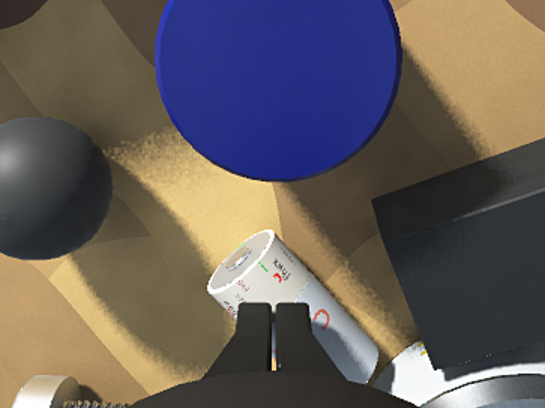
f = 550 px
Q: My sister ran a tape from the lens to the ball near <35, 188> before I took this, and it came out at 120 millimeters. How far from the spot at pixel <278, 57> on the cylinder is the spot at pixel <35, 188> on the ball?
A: 62 millimeters
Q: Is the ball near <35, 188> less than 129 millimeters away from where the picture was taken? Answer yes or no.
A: yes
